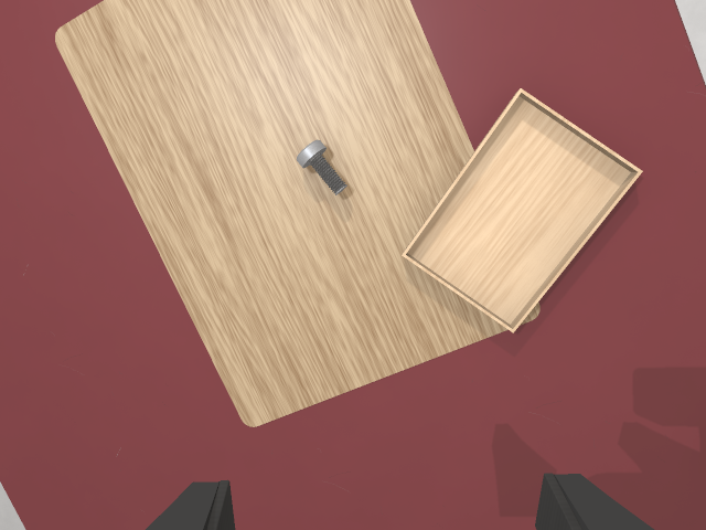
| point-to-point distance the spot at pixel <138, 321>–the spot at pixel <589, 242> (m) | 0.36 |
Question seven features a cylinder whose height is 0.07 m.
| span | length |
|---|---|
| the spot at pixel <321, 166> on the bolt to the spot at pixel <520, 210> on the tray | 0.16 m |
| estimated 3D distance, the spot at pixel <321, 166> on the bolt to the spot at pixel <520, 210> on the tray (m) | 0.16 |
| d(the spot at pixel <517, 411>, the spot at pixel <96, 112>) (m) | 0.44 |
